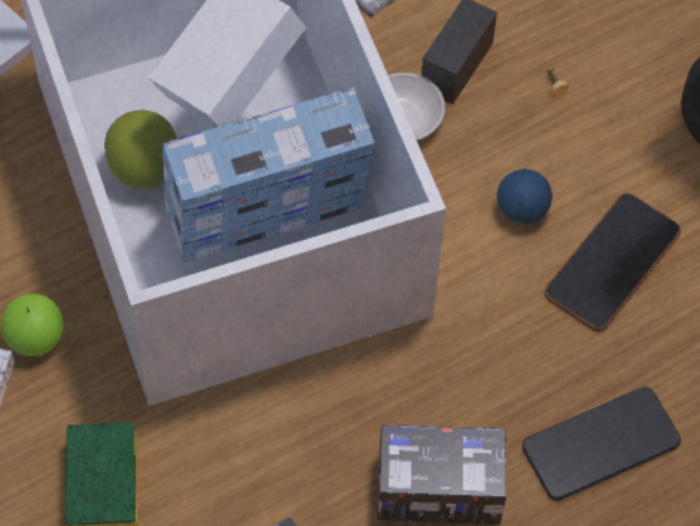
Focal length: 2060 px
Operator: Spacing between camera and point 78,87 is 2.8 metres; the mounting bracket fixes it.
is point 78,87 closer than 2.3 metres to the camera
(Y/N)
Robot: N
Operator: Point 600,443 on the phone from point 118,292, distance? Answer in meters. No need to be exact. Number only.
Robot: 0.6
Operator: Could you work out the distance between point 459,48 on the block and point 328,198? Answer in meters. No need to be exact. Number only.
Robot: 0.3
